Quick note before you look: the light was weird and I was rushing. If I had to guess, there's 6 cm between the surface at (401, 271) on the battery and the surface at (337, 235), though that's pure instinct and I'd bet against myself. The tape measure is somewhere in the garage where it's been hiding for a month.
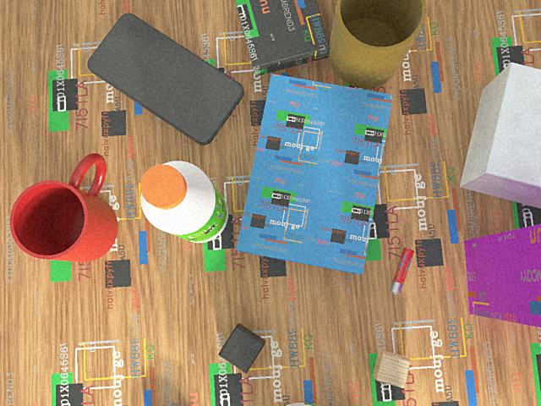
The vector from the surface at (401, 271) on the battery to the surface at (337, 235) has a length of 7 cm.
